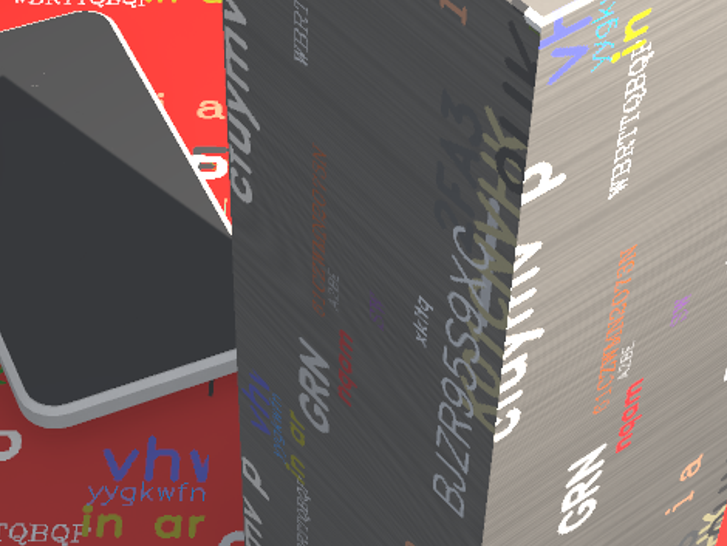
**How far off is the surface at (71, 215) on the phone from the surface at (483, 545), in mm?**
216 millimeters

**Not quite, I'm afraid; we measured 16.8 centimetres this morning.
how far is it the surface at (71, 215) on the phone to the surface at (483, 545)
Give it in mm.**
168 millimeters

